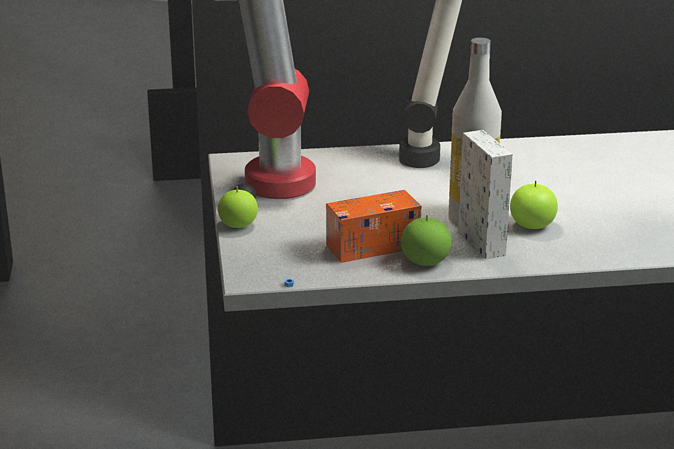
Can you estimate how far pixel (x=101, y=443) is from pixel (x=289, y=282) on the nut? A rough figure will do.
about 123cm

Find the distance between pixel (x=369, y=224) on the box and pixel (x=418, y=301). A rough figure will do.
about 92cm

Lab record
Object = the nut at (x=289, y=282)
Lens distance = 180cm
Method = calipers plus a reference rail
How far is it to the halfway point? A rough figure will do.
90cm

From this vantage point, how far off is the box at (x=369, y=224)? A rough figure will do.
about 185cm

